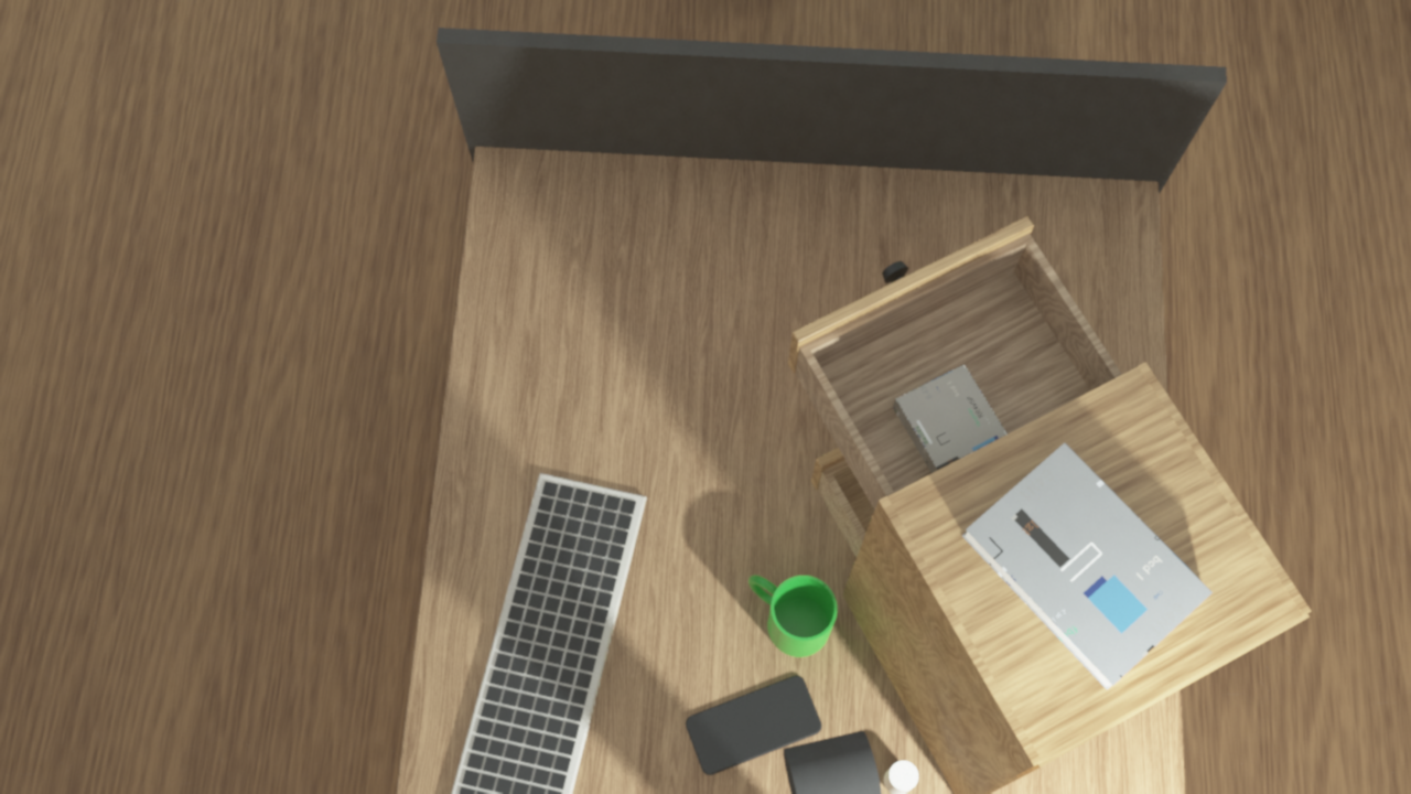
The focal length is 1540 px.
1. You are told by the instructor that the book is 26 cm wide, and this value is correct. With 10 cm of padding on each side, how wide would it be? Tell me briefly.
That would be 46 cm.
